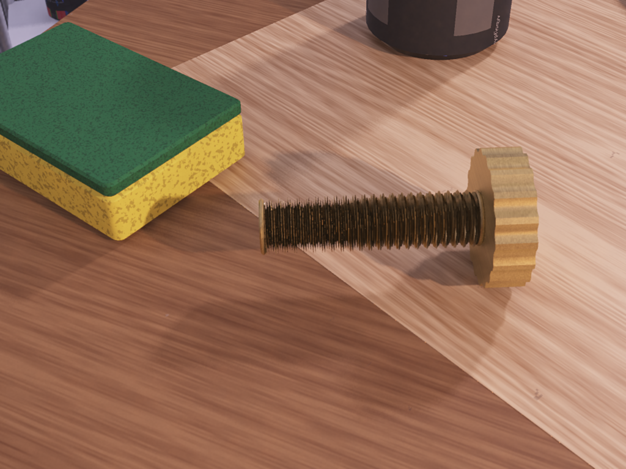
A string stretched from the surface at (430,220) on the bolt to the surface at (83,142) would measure 134 millimeters.
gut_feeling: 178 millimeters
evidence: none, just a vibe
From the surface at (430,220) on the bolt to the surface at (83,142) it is 134 millimeters.
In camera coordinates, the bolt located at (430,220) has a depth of 298 millimeters.
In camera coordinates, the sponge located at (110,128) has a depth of 341 millimeters.
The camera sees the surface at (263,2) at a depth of 478 millimeters.
